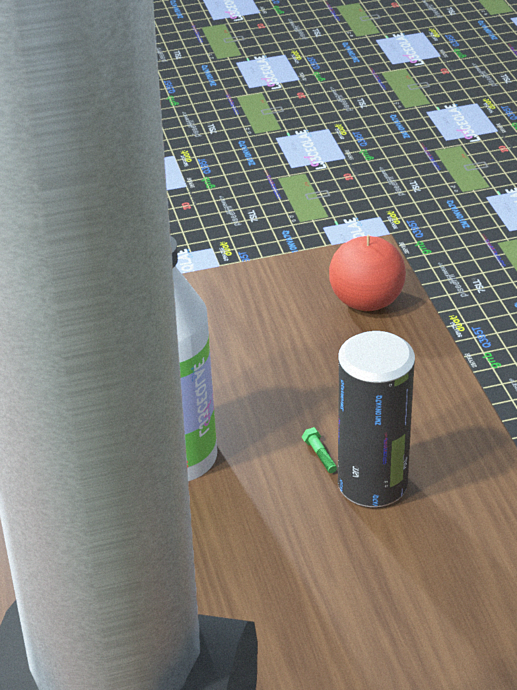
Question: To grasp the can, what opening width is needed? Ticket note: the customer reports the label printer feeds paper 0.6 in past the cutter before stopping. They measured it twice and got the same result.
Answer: 2 in

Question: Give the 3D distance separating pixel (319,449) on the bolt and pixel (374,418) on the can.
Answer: 4.3 in

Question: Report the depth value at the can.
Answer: 38.3 in

